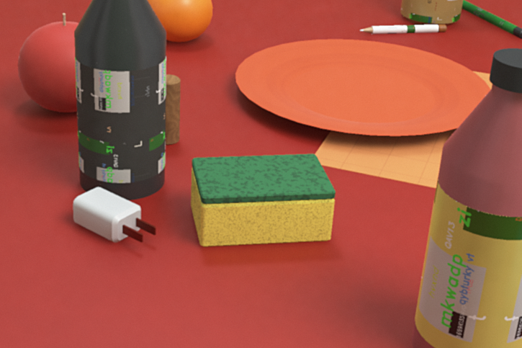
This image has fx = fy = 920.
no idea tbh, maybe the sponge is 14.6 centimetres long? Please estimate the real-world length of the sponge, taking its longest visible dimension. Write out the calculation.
Distance from the camera ≈ 63.8 cm
Edge pixels: (191, 202), (334, 197)
Size in pixels = √((334 − 191)² + (202 − 197)²) = 143 px
True size = distance from the camera × size in pixels / focal length = 63.8 × 143 / 920 = 9.9 cm
